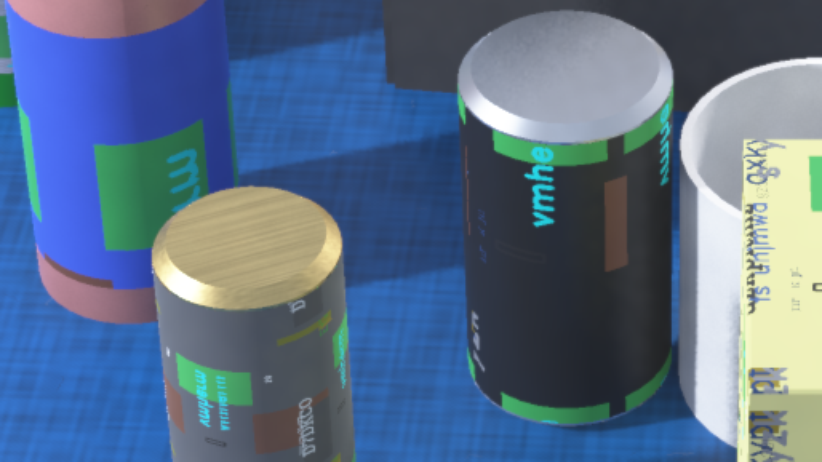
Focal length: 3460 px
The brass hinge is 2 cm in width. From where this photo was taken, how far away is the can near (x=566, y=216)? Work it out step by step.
Real size ≈ 6.4 cm
Edges: (462, 219), (670, 219)
Size in the image = 670 − 462 = 208 px
Depth = focal length × real size ÷ size in the image = 3460 × 6.4 ÷ 208 = 106.5 cm
